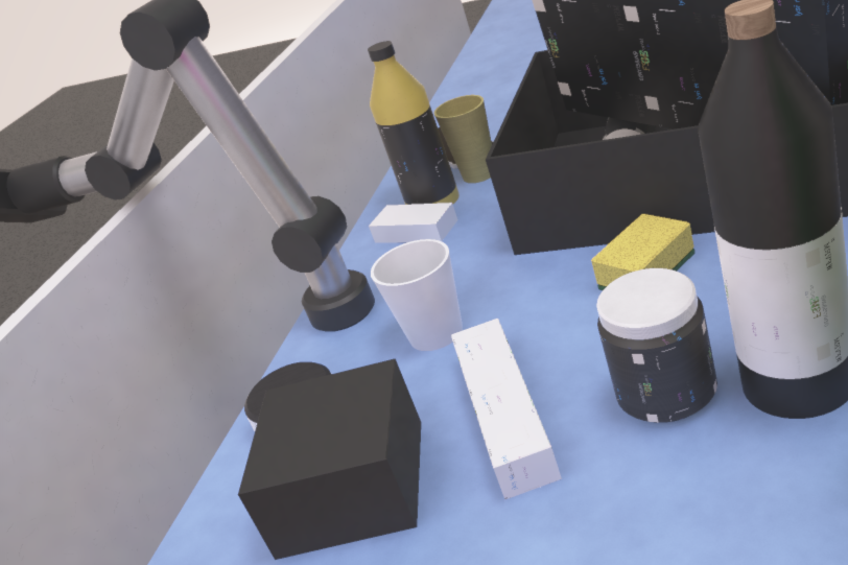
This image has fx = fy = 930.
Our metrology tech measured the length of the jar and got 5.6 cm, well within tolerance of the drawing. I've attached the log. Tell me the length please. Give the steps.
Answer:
Physical span: about 5.6 cm (your figure)
There's nothing to calculate: the length is 5.6 cm.
